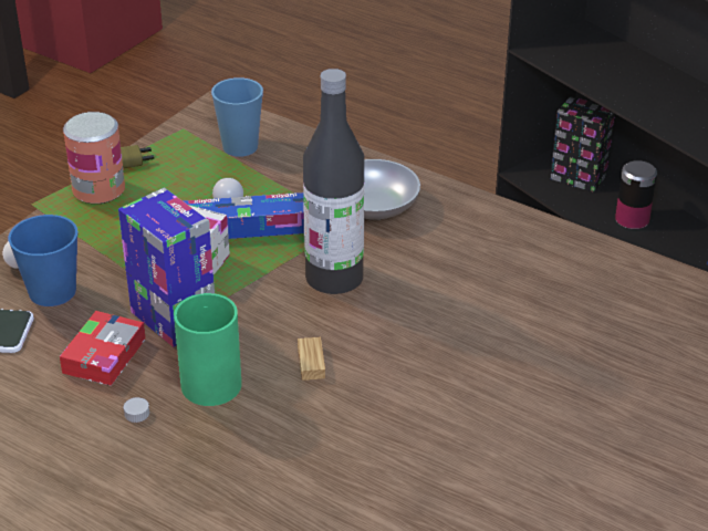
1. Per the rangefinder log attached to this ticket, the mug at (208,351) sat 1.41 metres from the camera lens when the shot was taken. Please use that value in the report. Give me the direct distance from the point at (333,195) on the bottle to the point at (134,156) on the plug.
0.39 metres.
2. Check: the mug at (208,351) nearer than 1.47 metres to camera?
Yep.
